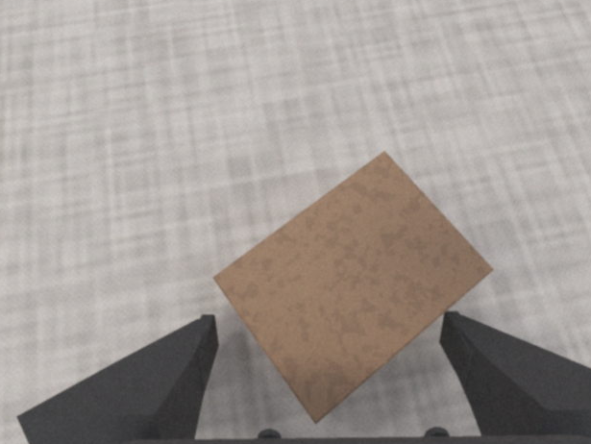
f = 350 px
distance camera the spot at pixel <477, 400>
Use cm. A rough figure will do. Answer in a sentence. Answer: The distance from the camera to the spot at pixel <477, 400> is 10 cm.
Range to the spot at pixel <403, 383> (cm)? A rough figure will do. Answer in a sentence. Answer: The distance from the camera to the spot at pixel <403, 383> is 13 cm.
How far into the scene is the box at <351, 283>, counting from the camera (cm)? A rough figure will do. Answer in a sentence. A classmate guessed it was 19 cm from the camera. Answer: The box at <351, 283> is at a depth of 11 cm.
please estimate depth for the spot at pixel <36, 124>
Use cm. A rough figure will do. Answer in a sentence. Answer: The spot at pixel <36, 124> sits 17 cm from the camera.
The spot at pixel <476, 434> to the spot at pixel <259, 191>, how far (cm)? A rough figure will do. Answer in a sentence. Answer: The direct distance between the spot at pixel <476, 434> and the spot at pixel <259, 191> works out to 13 cm.
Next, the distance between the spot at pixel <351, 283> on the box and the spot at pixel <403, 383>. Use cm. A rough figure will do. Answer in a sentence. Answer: The direct distance between the spot at pixel <351, 283> on the box and the spot at pixel <403, 383> works out to 6 cm.
